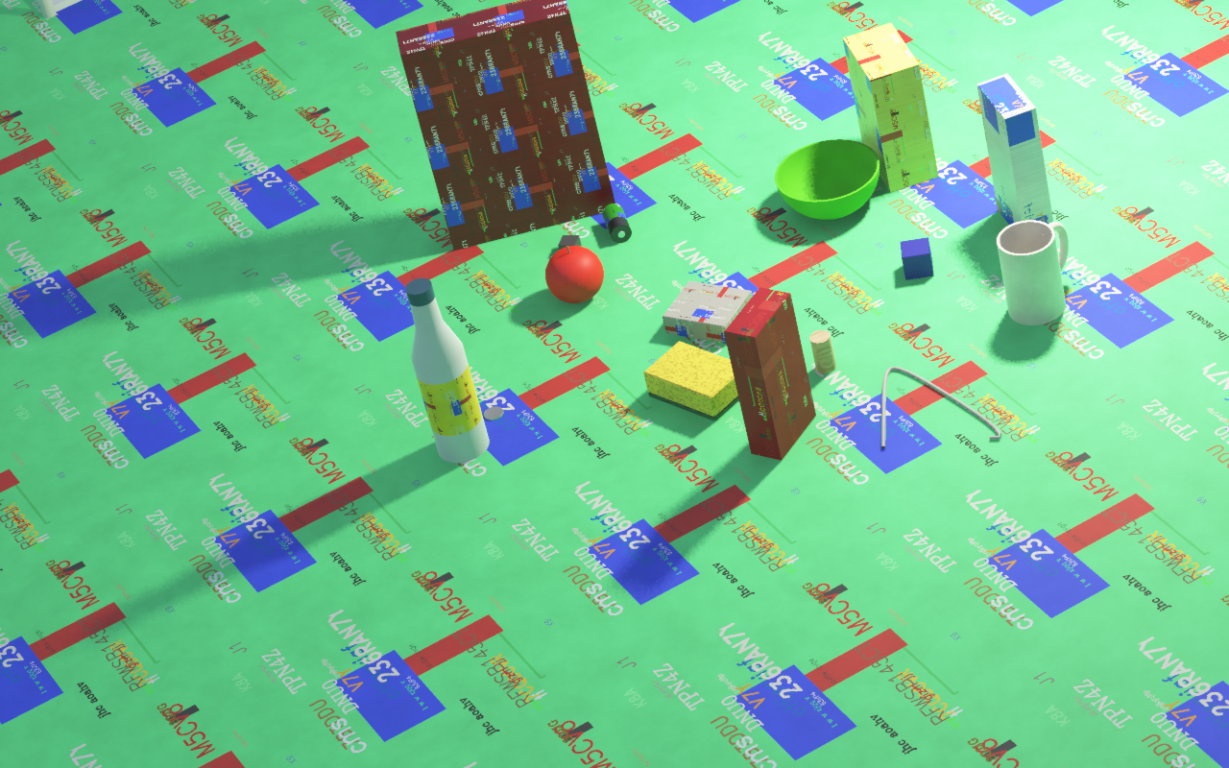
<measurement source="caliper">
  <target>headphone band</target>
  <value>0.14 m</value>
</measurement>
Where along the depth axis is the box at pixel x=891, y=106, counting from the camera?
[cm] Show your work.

True size ≈ 19.2 cm
Endpoints: (876, 28), (906, 186)
Size in pixels = √((906 − 876)² + (186 − 28)²) = 161 px
Focal length ≈ 3850 px
Distance = focal length × true size / size in pixels = 3850 × 19.2 / 161 = 459.1 cm
